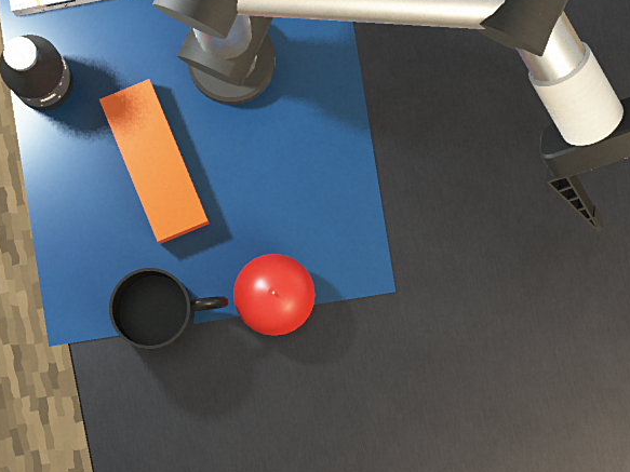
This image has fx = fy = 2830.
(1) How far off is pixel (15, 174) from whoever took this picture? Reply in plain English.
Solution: Along the camera's viewing axis, pixel (15, 174) is 3.59 metres out.
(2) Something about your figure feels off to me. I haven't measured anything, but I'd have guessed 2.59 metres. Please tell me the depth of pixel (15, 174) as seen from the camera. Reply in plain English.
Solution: The depth of pixel (15, 174) is 3.59 metres.
